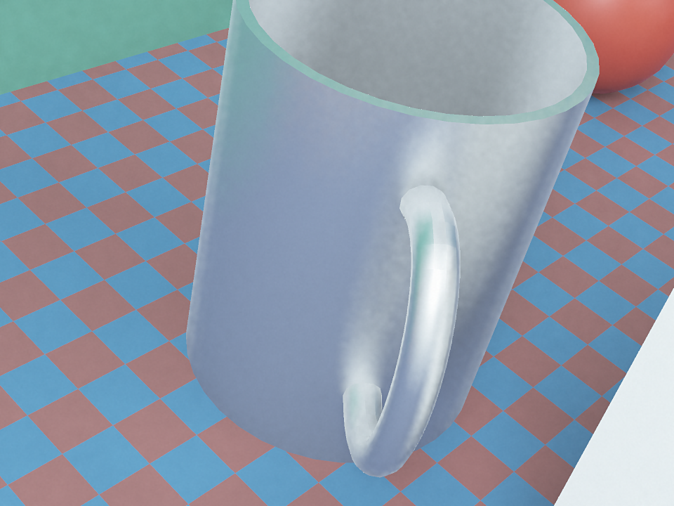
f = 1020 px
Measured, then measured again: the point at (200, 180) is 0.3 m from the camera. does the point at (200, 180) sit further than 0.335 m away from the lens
No.
